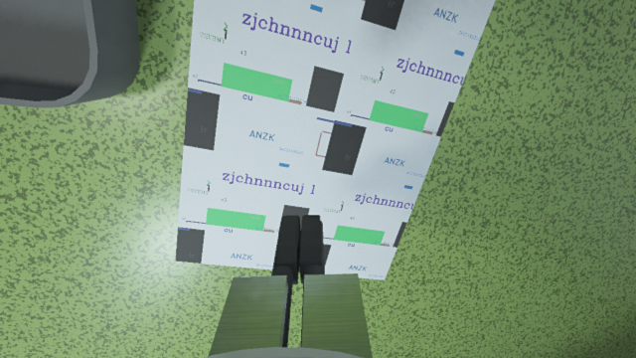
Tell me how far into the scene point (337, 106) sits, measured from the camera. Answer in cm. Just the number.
22

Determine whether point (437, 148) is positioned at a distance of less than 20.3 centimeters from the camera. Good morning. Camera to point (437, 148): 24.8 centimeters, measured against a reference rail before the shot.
no

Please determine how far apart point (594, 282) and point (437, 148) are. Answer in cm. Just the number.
31.3

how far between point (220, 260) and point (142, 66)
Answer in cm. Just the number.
17

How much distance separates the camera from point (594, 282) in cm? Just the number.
35.3

